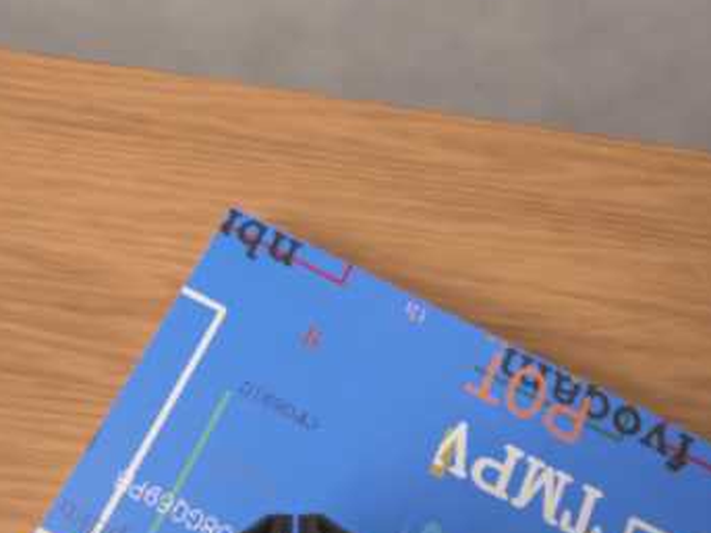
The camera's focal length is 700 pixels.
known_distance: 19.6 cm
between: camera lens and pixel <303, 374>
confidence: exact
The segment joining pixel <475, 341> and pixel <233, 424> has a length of 7.3 cm.
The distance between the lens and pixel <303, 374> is 19.6 cm.
